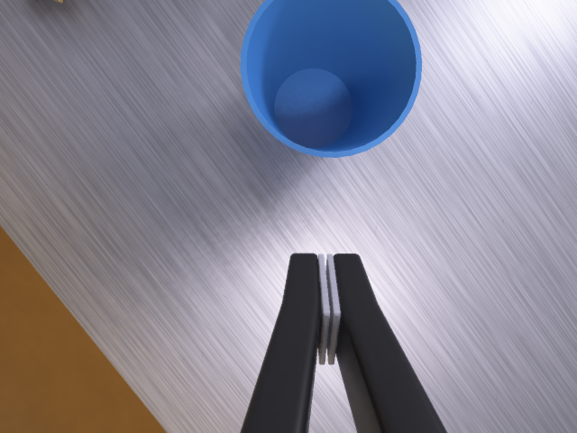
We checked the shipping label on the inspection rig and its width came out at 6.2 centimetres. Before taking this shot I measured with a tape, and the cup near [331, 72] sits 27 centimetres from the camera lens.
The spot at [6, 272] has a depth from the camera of 62.9 centimetres.
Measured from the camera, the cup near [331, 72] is 27 centimetres away.
